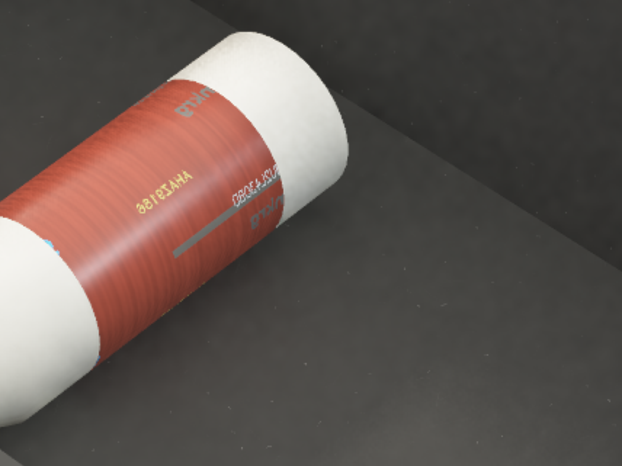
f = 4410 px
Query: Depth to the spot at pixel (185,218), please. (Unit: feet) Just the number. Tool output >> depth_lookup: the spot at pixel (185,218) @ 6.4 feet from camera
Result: 6.4
